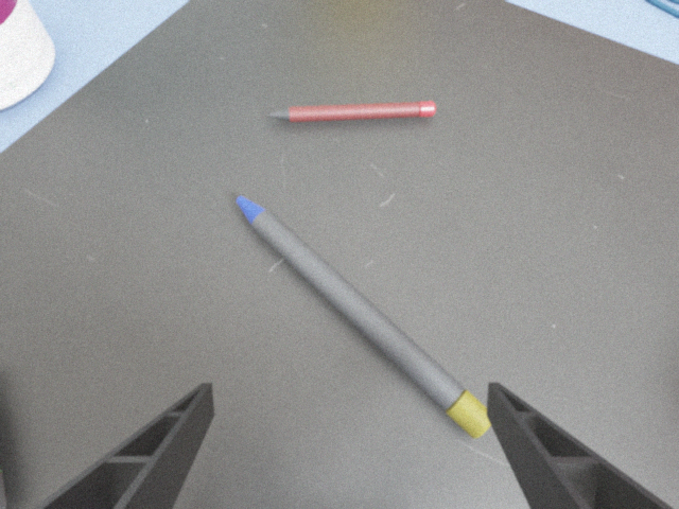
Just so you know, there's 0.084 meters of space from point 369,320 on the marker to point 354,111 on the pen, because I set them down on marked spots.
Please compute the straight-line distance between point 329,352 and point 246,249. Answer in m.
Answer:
Roughly 0.043 meters
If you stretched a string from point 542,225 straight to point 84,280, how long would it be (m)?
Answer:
Roughly 0.151 meters
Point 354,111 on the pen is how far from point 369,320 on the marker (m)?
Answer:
0.084 meters
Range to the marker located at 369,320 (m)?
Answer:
Roughly 0.123 meters
